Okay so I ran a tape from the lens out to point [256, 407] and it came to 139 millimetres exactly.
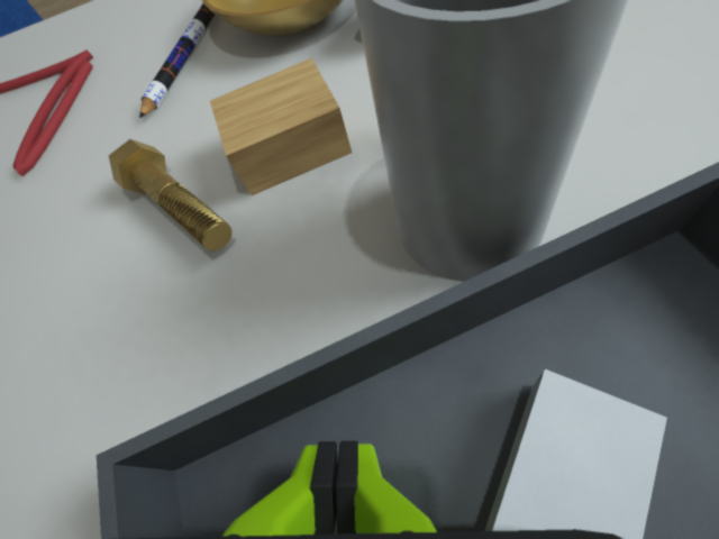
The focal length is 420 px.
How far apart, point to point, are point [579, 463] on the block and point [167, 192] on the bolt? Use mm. 205
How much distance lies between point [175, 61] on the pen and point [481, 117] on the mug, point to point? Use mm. 263
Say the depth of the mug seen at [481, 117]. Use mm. 101
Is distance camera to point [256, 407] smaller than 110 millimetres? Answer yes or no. no
